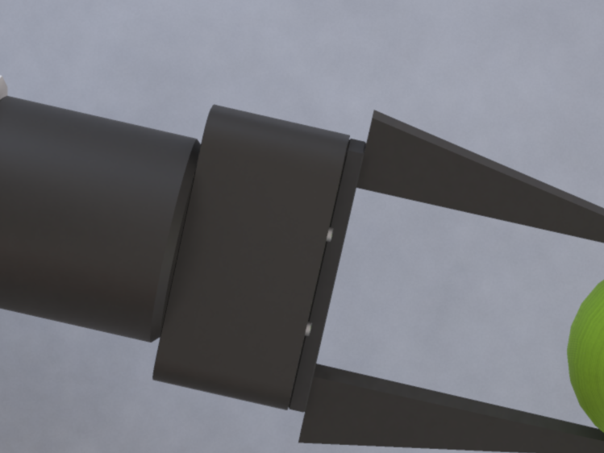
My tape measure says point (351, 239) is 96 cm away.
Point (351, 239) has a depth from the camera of 96 cm.
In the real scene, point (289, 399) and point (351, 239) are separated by 17 cm, point to point.
